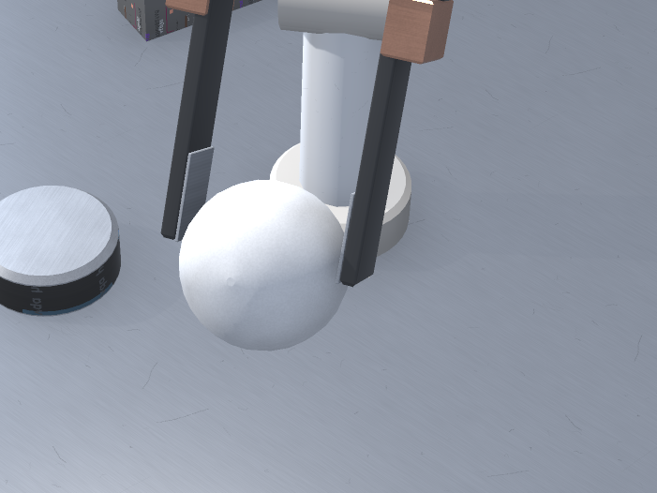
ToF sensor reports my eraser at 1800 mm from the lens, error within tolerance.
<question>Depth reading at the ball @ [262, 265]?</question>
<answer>About 650 mm.</answer>
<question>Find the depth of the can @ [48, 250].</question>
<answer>About 1045 mm.</answer>
